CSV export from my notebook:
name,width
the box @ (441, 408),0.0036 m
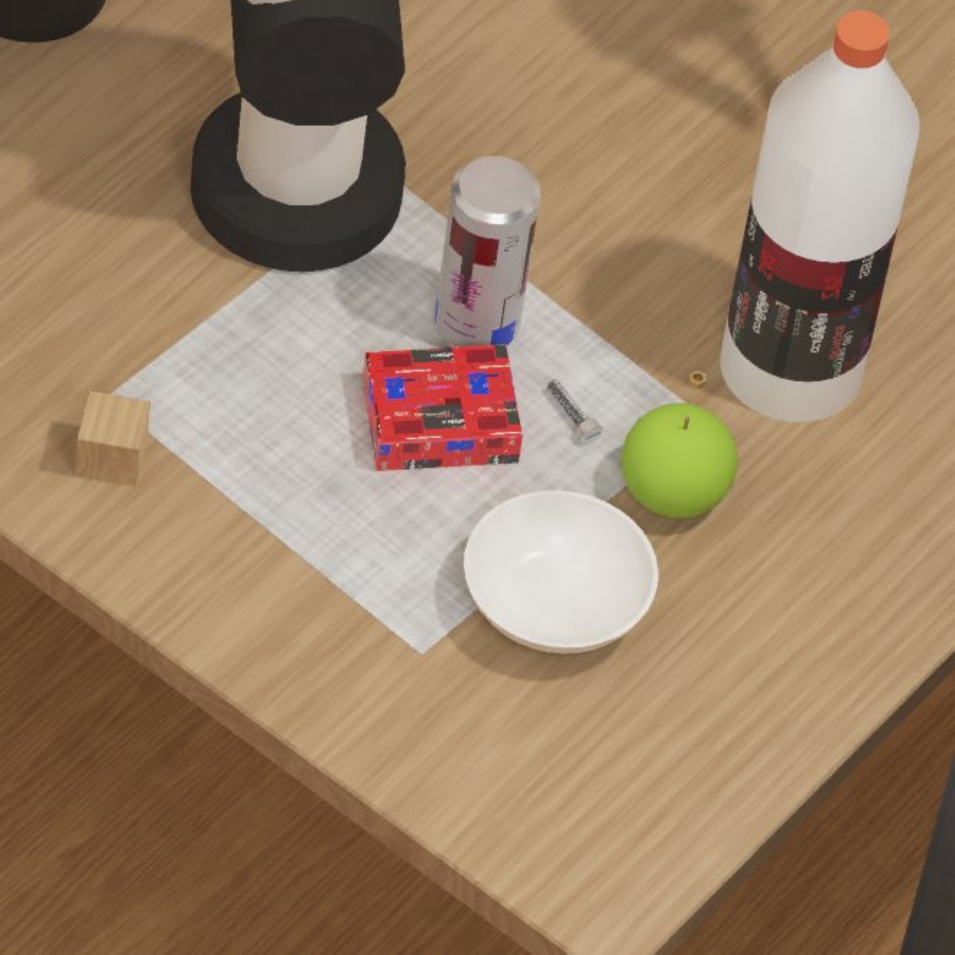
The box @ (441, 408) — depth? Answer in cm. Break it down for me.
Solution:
0.0036 m can't be right, so I'll go by the picture.
True size ≈ 9.0 cm
Endpoints: (368, 411), (516, 403)
Size in pixels = √((516 − 368)² + (411 − 403)²) = 148 px
Focal length ≈ 5850 px
Depth = focal length × true size / size in pixels = 5850 × 9.0 / 148 = 355.7 cm
